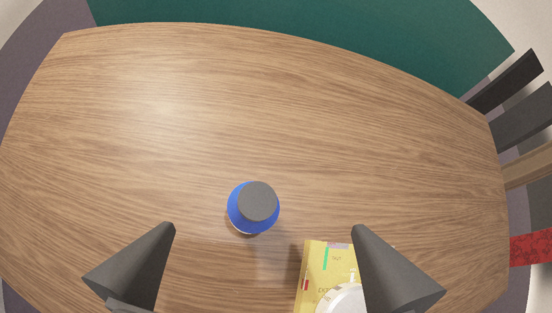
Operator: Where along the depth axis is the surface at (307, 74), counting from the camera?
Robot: 36.8 cm.
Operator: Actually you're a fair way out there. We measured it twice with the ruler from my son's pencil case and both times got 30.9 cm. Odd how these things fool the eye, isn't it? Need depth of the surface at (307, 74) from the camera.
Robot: 30.9 cm.
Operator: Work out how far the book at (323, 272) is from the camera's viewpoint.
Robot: 19.3 cm.
